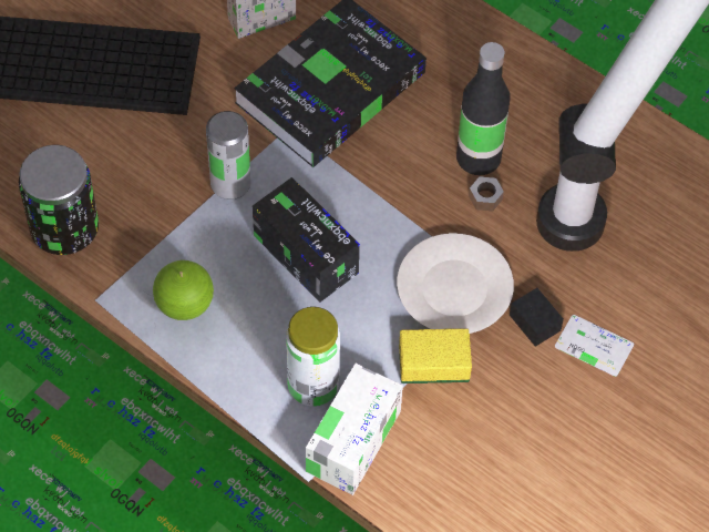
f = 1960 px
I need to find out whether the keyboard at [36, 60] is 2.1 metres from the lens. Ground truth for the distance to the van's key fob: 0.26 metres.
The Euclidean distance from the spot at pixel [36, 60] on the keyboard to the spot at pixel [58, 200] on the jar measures 0.32 metres.
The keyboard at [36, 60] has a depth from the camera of 2.65 metres.
